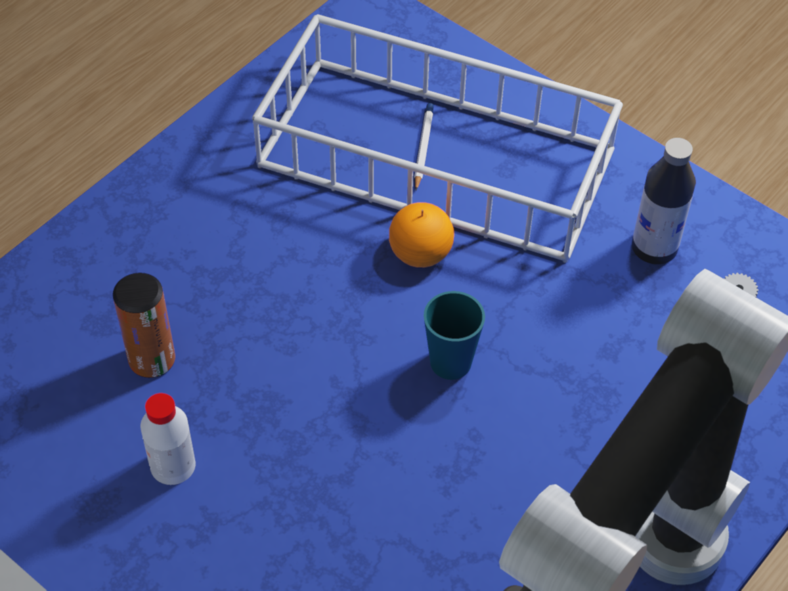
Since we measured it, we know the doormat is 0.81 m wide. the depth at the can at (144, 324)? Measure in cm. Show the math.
True size ≈ 5.1 cm
Opposite edges: (121, 329), (168, 320)
Size in the image = √((168 - 121)² + (329 - 320)²) = 48 px
Focal length ≈ 1500 px
Distance = focal length · true size / size in the image = 1500 · 5.1 / 48 = 159.4 cm
